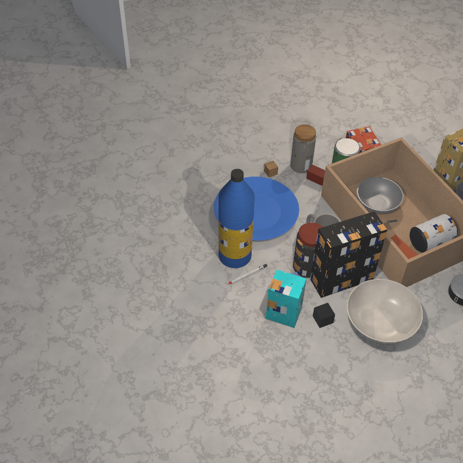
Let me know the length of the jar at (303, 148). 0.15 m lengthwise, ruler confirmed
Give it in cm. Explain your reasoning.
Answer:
Actual size ≈ 15.0 cm (given)
There's nothing to calculate: the length is 15.0 cm.
